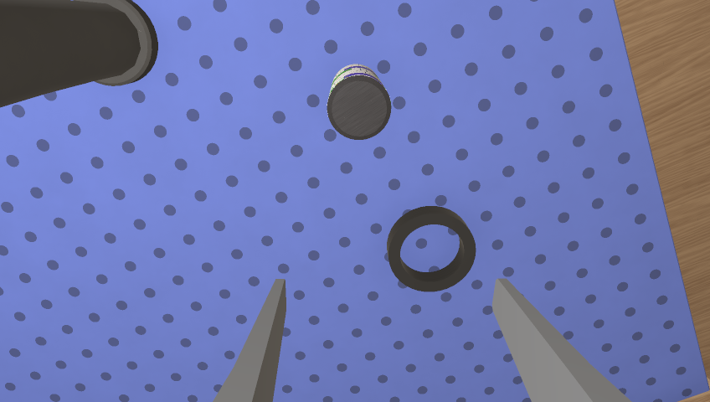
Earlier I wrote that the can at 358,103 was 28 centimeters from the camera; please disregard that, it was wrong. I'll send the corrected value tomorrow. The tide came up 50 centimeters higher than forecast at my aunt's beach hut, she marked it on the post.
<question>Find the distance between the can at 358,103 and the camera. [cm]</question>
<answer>About 37.7 centimeters.</answer>
